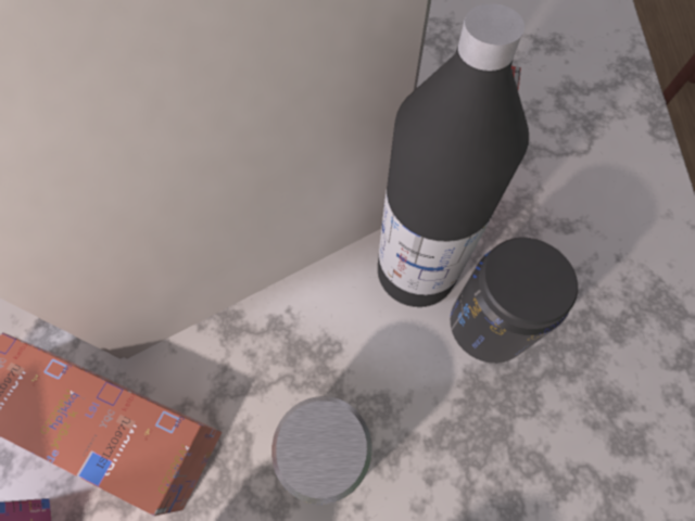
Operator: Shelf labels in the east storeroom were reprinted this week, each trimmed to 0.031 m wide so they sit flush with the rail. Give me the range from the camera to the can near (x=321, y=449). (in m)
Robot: Roughly 0.342 m from the viewpoint.
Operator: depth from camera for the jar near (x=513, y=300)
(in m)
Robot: 0.369 m or so.
